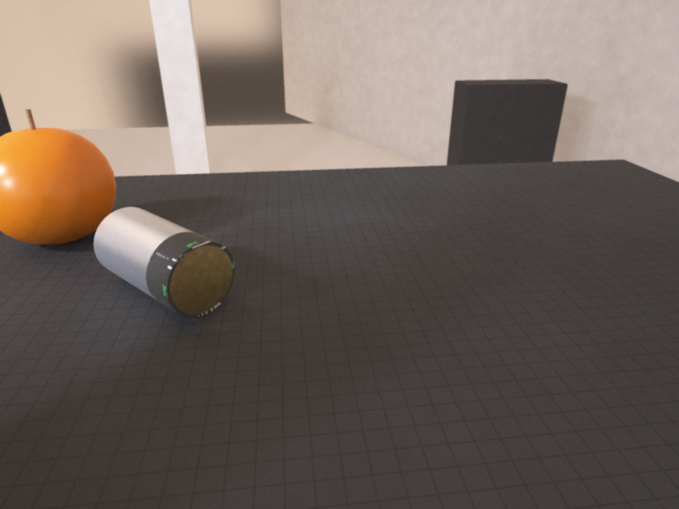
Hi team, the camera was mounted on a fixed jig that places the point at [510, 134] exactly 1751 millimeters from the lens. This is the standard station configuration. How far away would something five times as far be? 8755 millimeters
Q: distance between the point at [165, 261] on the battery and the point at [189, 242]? 12 millimeters
